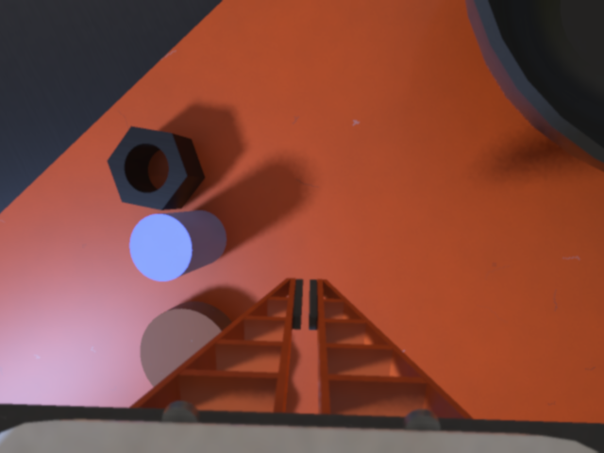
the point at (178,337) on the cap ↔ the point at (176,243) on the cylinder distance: 0.05 m
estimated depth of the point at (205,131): 0.171 m
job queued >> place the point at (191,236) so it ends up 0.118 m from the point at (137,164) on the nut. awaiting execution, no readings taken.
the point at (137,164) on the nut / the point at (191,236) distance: 0.052 m
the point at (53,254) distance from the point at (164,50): 0.113 m
